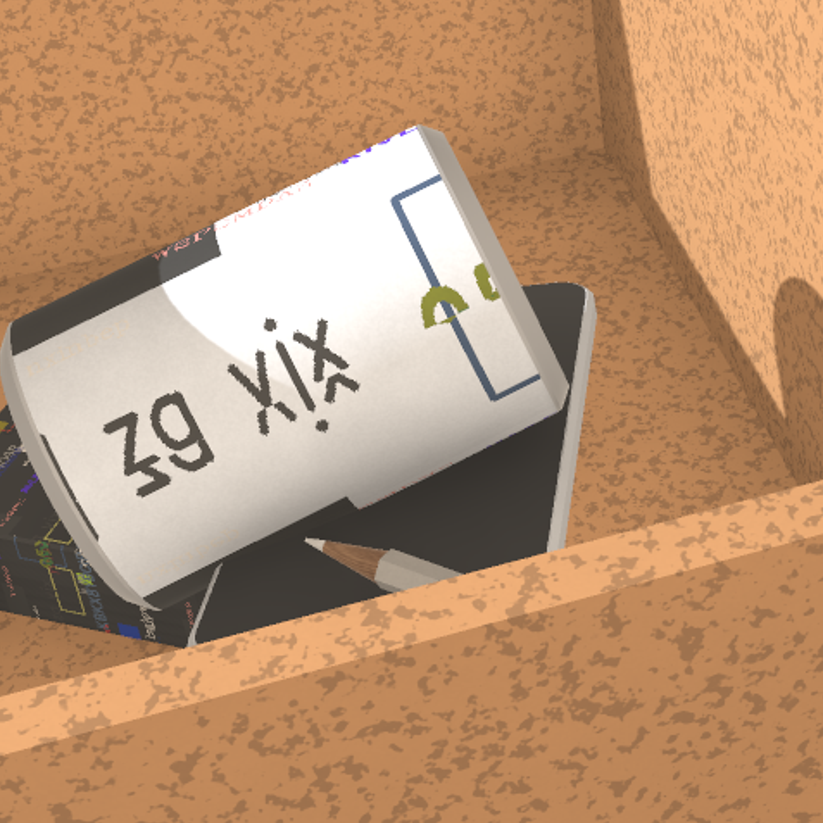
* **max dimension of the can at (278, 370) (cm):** 10.9
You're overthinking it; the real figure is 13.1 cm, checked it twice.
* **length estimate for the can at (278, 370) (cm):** 13.1
